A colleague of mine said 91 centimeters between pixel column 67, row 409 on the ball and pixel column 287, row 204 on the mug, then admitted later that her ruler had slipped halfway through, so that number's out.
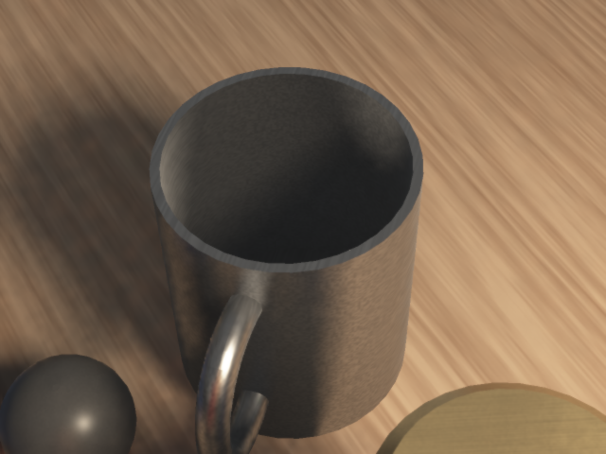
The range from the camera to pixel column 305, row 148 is 39 centimeters.
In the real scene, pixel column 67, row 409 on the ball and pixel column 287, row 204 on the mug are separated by 11 centimeters, point to point.
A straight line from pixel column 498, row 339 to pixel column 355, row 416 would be 6 centimeters long.
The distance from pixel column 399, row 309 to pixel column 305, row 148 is 6 centimeters.
